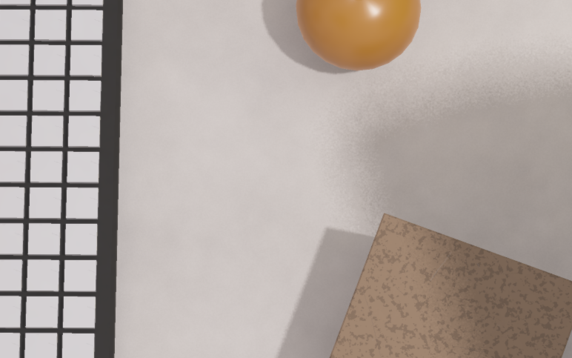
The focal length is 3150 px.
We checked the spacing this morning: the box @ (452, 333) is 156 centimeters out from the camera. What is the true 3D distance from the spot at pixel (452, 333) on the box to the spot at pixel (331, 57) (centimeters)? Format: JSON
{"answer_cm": 16}
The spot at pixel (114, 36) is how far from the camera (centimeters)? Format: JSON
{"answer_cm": 165}
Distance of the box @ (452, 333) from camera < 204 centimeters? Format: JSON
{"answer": true}
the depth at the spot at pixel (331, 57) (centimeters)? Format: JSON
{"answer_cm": 162}
